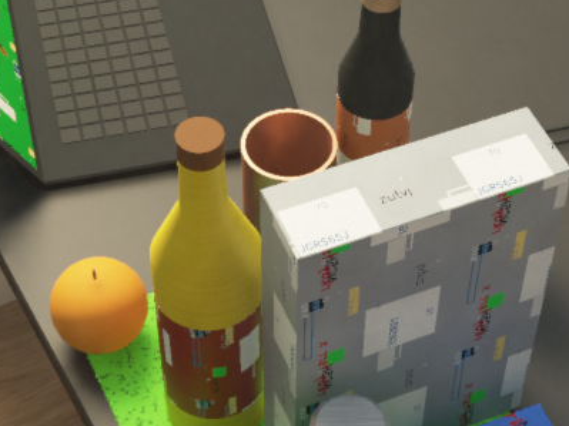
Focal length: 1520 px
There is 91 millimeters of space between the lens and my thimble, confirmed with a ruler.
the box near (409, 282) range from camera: 960 millimeters
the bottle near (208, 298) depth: 985 millimeters
